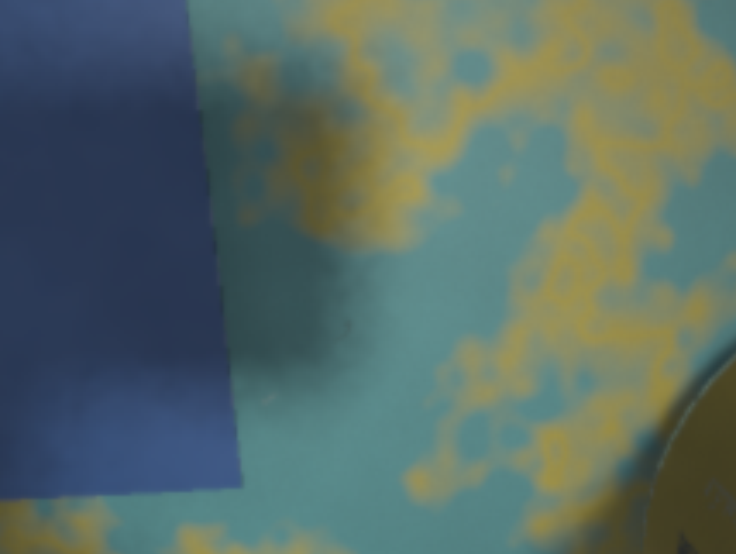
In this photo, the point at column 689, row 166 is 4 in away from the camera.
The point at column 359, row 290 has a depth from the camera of 4 in.
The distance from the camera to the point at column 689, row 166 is 4 in.
